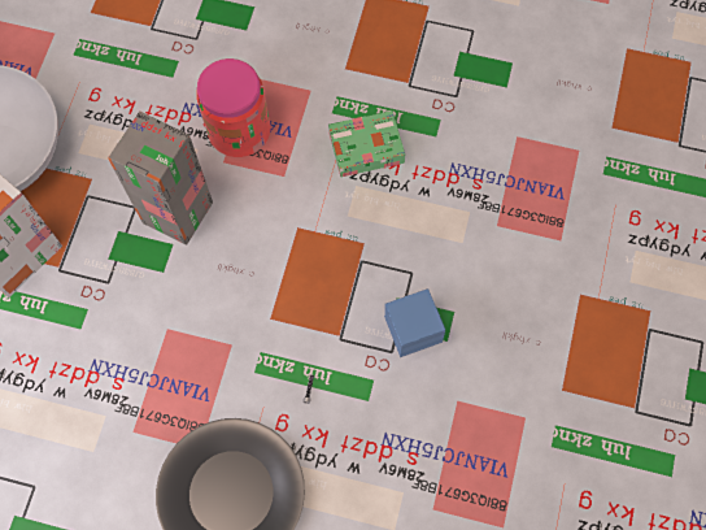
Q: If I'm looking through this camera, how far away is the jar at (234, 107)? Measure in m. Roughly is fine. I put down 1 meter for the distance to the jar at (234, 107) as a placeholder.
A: Roughly 1.3 meters from the viewpoint.
